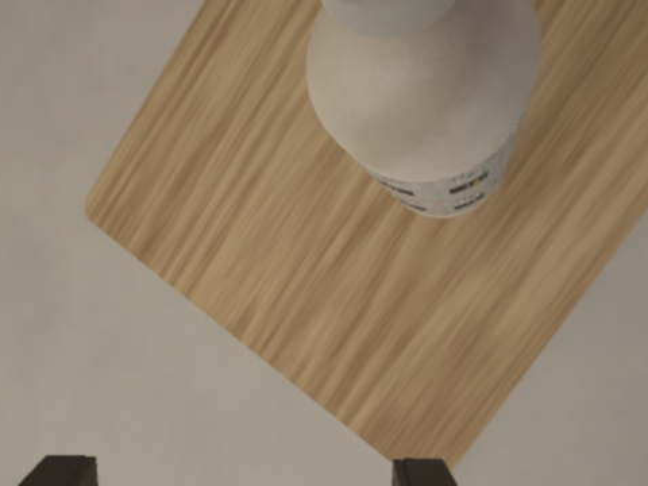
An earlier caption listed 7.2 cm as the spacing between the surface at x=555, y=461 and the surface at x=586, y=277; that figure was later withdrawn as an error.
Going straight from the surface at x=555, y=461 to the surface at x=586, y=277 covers 9 cm.
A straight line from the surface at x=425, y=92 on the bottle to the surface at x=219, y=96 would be 22.1 cm long.
